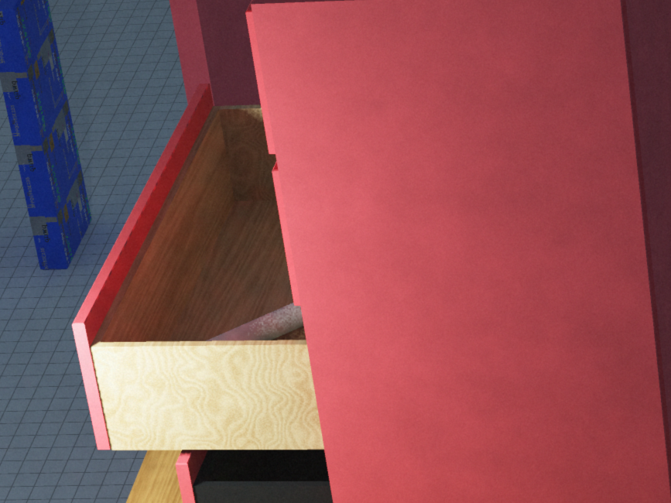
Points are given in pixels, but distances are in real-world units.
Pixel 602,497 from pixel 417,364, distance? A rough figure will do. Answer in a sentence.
It's about 0.2 m.
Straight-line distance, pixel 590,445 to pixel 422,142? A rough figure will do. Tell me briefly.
About 0.3 m.
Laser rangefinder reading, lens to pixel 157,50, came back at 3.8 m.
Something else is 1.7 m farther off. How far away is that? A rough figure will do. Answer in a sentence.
It works out to 5.5 m.
